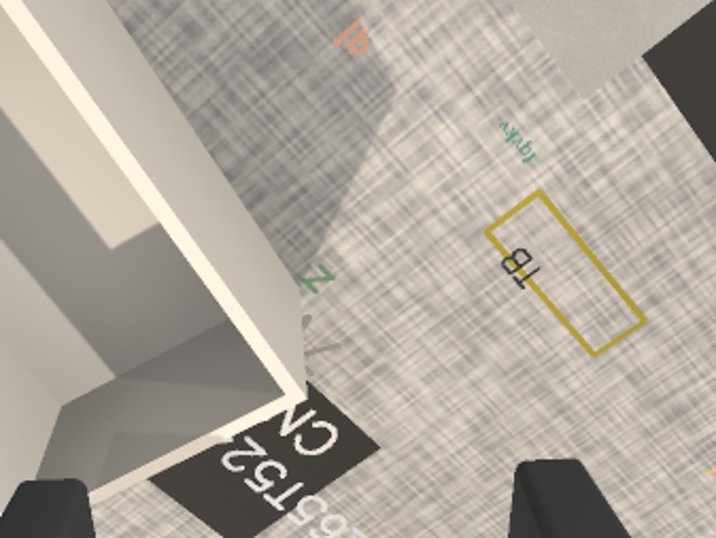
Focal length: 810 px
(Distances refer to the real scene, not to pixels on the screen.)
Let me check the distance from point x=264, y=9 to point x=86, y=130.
0.053 m
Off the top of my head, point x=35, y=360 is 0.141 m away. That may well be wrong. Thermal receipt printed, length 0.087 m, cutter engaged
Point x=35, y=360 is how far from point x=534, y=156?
0.147 m
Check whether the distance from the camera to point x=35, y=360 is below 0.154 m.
Nope
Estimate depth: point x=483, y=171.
0.214 m
